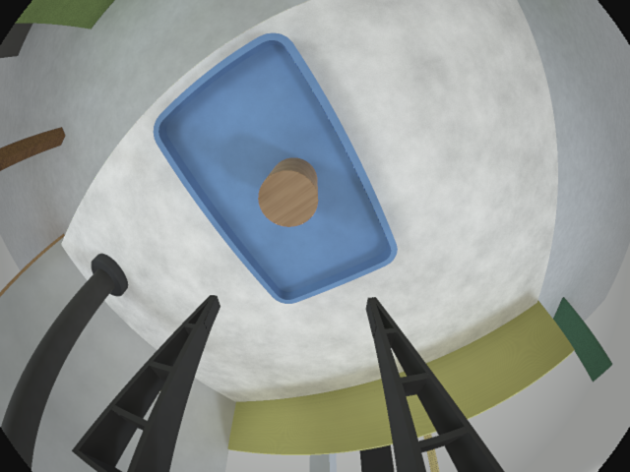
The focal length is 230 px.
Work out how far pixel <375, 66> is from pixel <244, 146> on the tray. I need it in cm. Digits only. 15.6
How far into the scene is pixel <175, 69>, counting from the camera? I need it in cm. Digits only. 61.8
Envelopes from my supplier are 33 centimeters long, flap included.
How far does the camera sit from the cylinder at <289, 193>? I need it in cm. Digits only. 18.1
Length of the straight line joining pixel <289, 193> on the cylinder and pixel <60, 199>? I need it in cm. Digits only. 186.3
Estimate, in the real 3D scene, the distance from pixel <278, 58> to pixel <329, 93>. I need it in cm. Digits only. 6.3
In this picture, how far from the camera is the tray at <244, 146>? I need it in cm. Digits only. 21.6
